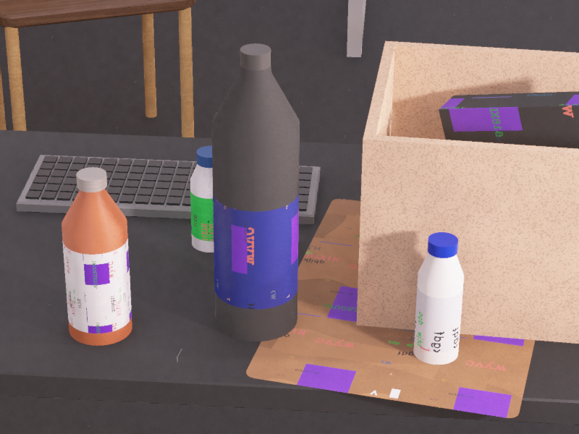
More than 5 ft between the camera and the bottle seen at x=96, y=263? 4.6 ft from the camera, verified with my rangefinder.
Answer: No
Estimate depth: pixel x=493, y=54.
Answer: 5.1 ft
